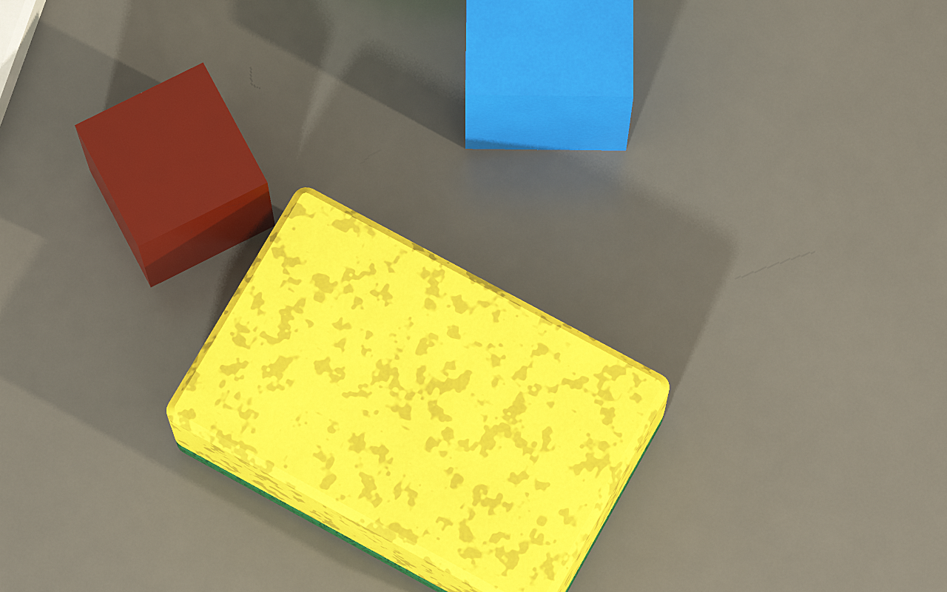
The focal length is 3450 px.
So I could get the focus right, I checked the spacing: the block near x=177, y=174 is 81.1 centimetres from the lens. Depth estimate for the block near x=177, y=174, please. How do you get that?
Distance ≈ 81.1 cm (from the question)
There's nothing to calculate: the depth is 81.1 cm.
